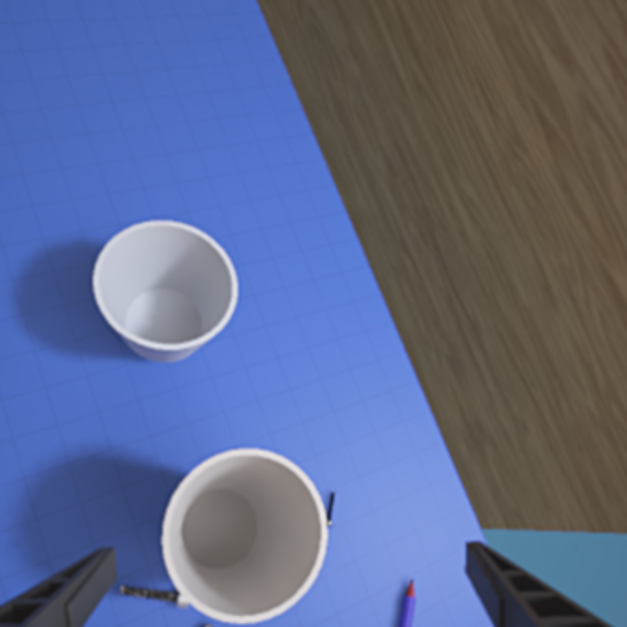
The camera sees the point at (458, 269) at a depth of 834 millimeters.
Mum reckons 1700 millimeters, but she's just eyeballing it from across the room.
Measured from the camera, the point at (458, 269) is 834 millimeters away.
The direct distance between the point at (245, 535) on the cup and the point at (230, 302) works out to 168 millimeters.
